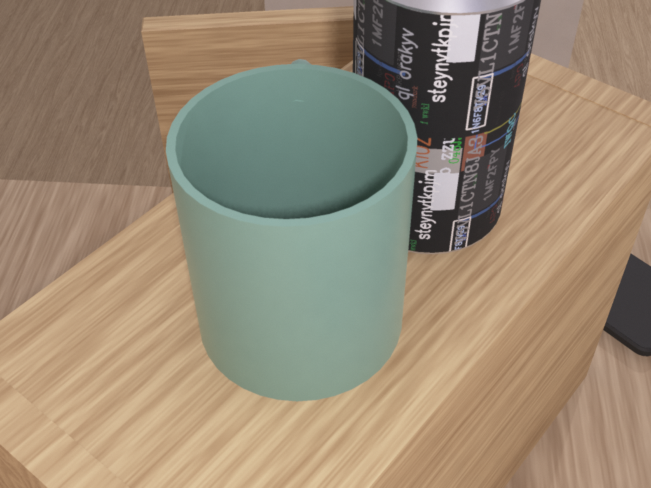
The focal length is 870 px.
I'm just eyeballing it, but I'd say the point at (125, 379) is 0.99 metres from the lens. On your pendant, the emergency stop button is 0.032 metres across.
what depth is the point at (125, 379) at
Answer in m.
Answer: That's 0.324 metres.
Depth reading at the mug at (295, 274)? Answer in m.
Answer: Somewhere near 0.265 metres.
